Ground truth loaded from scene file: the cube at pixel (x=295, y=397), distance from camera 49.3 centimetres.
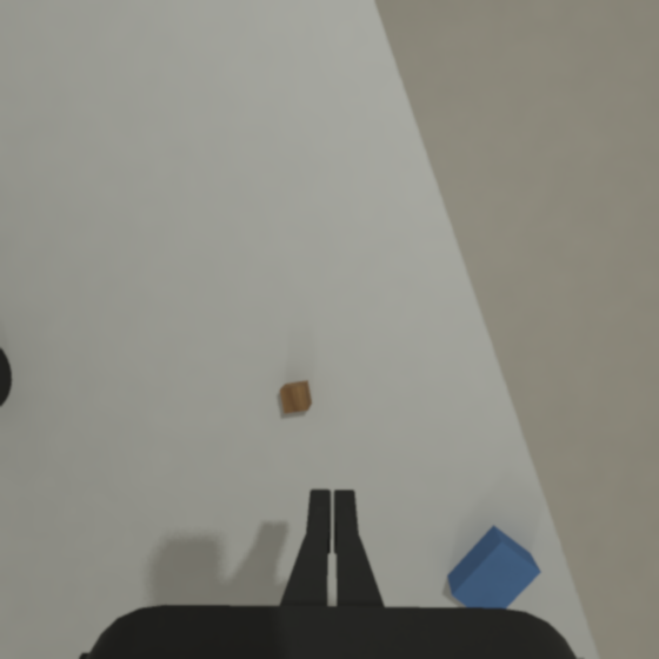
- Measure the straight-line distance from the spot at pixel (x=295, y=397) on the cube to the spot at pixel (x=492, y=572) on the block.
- 30.9 centimetres.
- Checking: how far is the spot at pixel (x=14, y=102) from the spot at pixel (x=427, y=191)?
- 53.2 centimetres.
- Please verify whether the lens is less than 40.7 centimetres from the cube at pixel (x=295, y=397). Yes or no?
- No.
